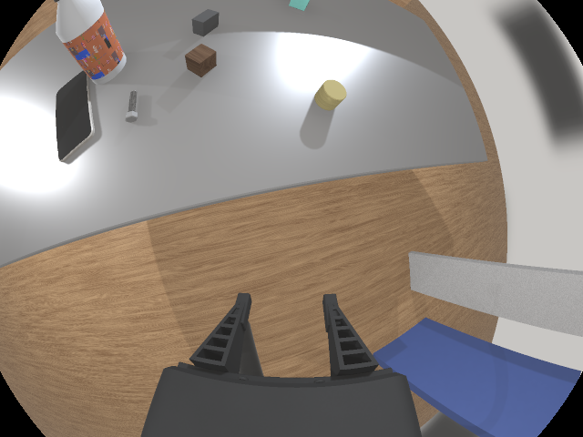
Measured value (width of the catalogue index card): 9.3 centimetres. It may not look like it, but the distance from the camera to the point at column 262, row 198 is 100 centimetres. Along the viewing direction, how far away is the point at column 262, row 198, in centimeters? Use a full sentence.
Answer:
The distance between the lens and the point at column 262, row 198 is 100 centimetres.
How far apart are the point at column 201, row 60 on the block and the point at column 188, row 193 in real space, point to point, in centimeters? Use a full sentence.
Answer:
Going straight from the point at column 201, row 60 on the block to the point at column 188, row 193 covers 16.4 centimetres.
